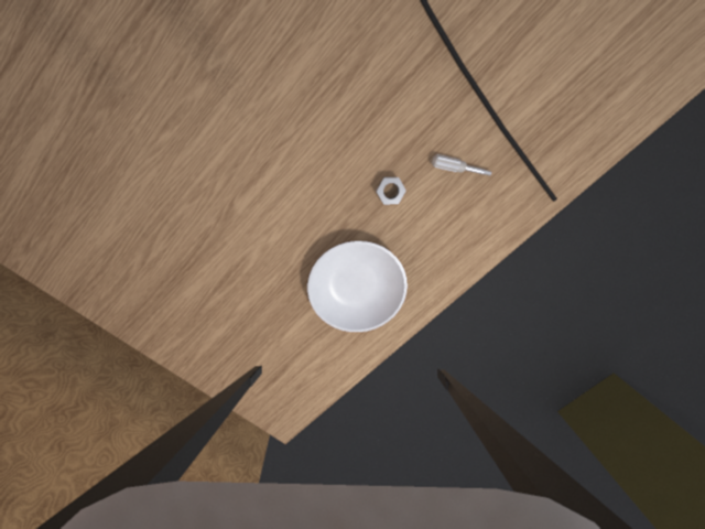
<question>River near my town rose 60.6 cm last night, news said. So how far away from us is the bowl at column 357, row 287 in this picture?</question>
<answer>44.7 cm</answer>
